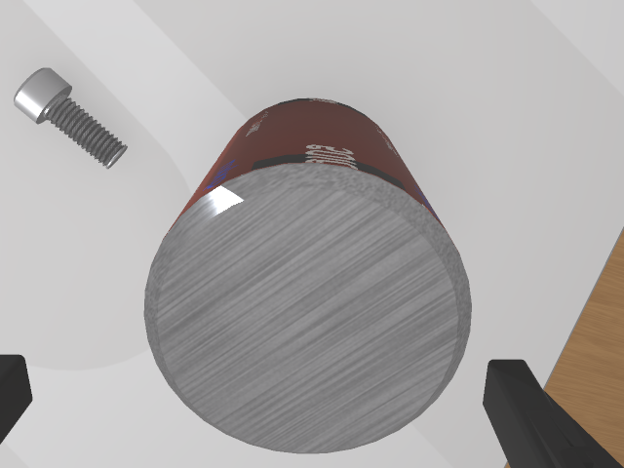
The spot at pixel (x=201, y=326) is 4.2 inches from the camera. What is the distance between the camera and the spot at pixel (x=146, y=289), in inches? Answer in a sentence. It's 4.2 inches away.
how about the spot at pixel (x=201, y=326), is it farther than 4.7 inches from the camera No
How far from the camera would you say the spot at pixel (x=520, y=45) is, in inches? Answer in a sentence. The camera is 7 inches from the spot at pixel (x=520, y=45).
